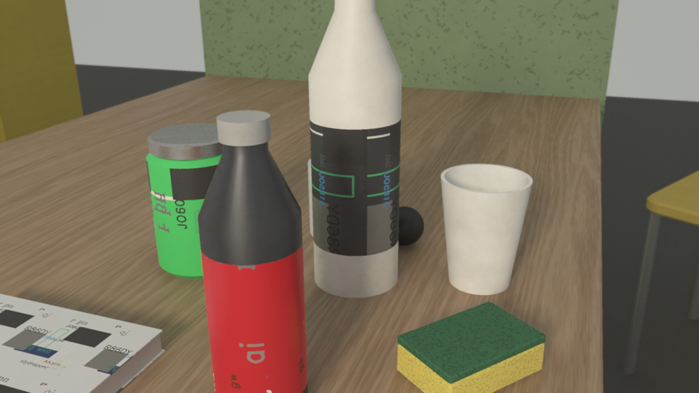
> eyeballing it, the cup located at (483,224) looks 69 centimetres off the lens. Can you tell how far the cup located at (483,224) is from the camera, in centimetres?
53.1
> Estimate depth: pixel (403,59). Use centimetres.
139.7
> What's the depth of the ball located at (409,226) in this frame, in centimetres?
63.6
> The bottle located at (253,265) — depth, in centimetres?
36.5
